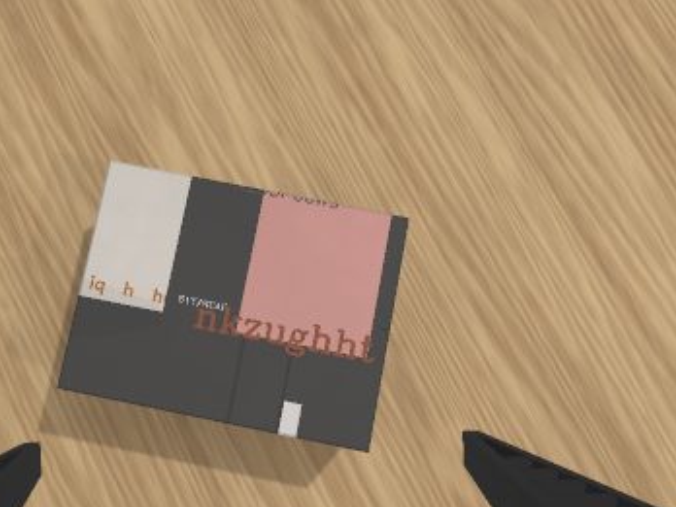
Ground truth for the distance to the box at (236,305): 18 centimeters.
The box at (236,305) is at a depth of 18 centimeters.
